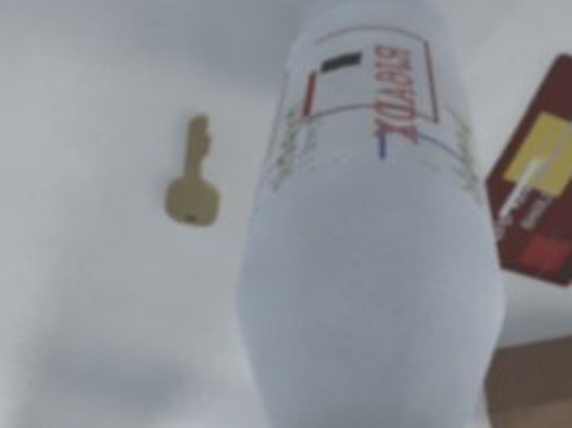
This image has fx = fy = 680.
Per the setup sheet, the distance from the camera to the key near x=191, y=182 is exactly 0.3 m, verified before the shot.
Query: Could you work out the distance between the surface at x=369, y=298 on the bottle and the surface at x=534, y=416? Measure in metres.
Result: around 0.246 m
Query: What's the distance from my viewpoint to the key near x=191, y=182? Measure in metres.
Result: 0.3 m
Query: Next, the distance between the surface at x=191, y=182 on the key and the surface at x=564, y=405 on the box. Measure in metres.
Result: around 0.216 m
